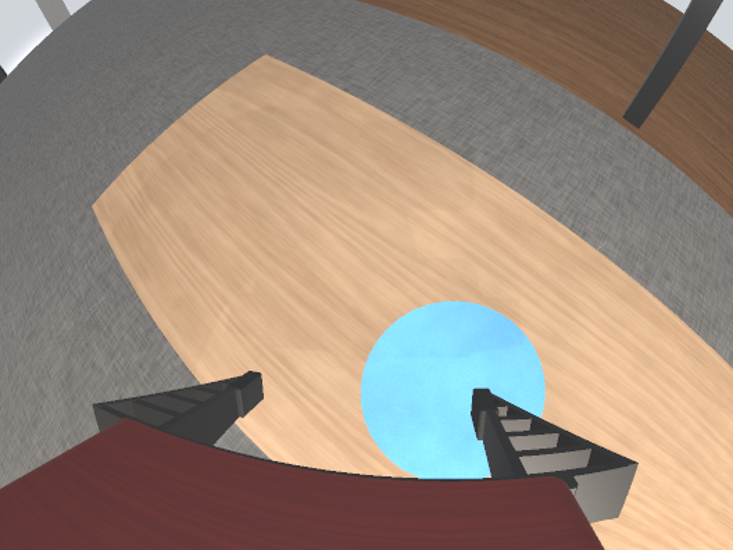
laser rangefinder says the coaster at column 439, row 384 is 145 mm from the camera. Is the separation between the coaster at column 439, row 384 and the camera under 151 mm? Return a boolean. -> True
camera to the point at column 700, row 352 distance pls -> 133 mm
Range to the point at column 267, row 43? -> 256 mm
